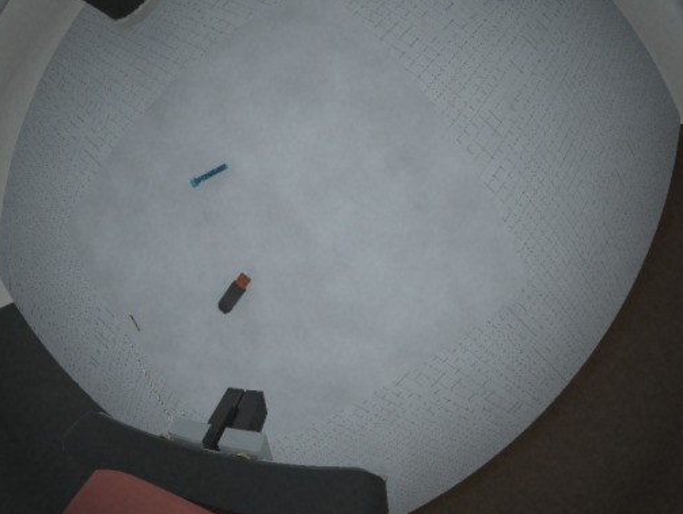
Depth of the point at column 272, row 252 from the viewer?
24.9 cm

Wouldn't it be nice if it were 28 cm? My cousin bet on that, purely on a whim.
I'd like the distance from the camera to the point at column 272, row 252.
24.9 cm

